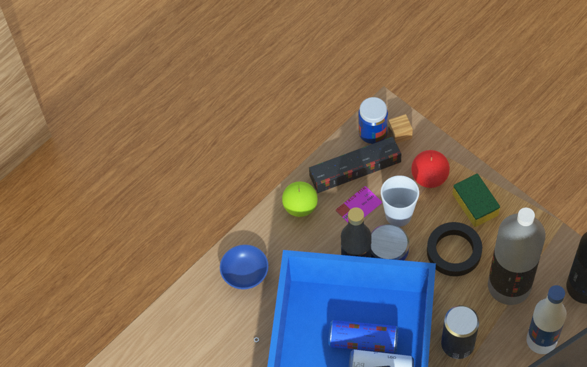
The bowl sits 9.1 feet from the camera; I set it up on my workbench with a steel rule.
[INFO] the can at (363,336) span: 0.4 feet.
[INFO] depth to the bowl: 9.1 feet.
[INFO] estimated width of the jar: 0.2 feet.
